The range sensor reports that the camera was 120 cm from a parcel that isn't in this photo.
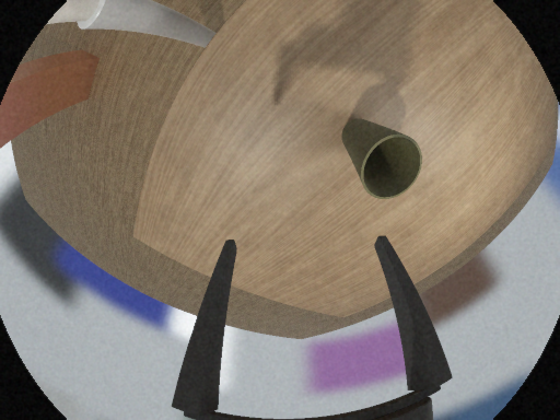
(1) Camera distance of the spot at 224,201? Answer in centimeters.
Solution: Approximately 33.8 cm.
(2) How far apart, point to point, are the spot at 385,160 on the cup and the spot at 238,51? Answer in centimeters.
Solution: My estimate is 24.7 cm.
